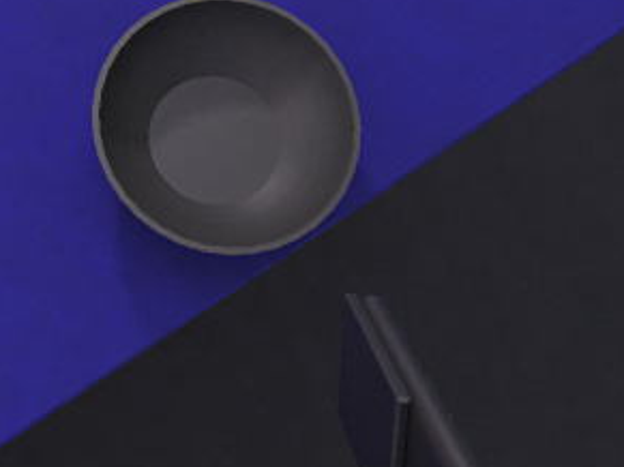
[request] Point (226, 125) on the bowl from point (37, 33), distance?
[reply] 10.4 cm
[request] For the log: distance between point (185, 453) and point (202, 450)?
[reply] 2.3 cm
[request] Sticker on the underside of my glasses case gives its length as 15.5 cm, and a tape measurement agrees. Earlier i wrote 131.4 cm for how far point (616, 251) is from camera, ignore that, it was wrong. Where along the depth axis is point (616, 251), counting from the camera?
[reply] 136 cm
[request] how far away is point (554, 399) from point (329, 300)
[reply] 33.8 cm
